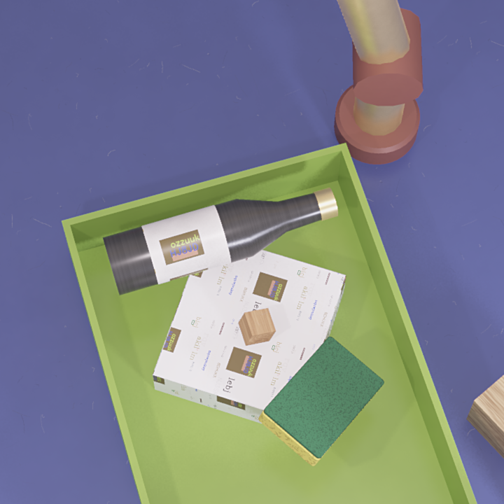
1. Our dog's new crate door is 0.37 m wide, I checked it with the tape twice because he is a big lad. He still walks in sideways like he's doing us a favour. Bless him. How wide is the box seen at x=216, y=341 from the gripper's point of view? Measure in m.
Around 0.14 m
